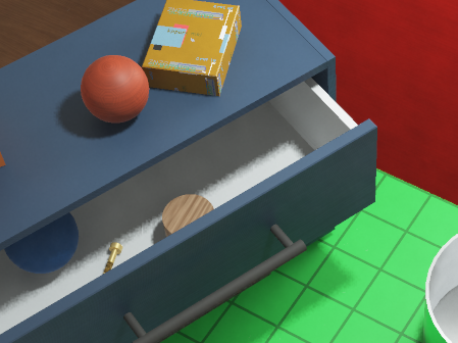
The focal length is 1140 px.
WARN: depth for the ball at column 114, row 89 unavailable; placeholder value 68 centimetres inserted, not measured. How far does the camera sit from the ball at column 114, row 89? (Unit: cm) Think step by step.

True span ≈ 5.5 cm
Edge pixels: (81, 88), (148, 88)
Span in the image = 148 − 81 = 67 px
Distance from the camera = focal length × true span / span in the image = 1140 × 5.5 / 67 = 93.6 cm
